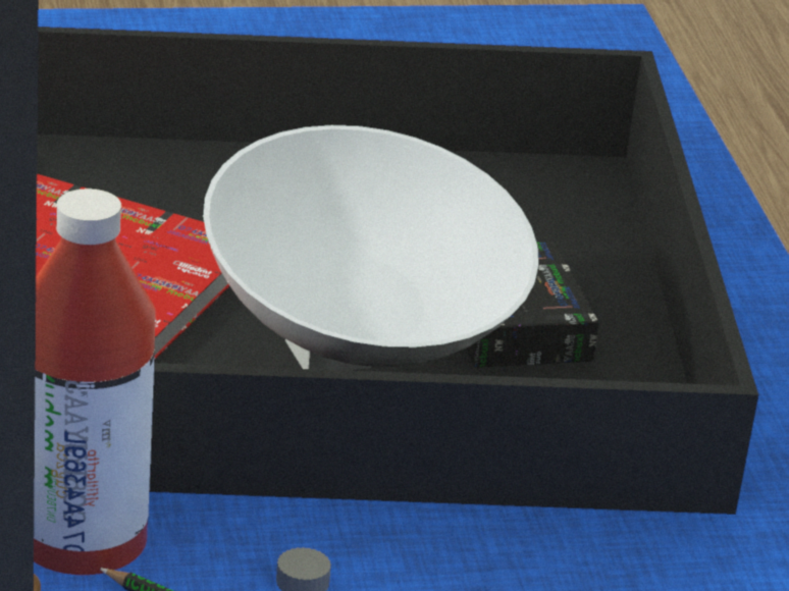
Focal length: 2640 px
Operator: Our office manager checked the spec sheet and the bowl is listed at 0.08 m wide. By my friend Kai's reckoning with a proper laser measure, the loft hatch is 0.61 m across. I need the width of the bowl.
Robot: 0.08 m
